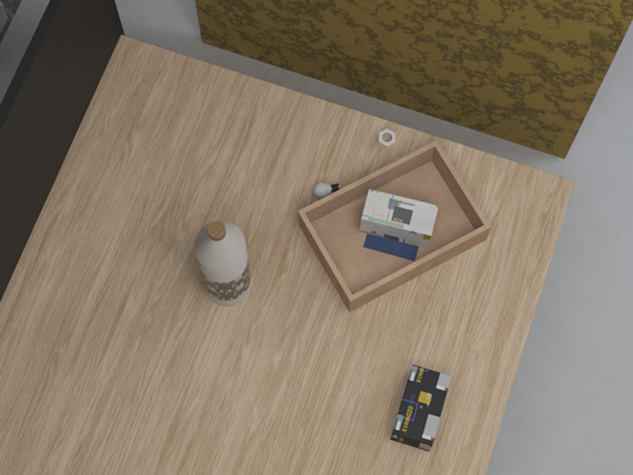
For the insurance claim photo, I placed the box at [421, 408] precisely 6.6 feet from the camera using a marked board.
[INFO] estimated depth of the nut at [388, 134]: 7.3 feet
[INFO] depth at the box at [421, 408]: 6.6 feet
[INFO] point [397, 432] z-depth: 6.6 feet
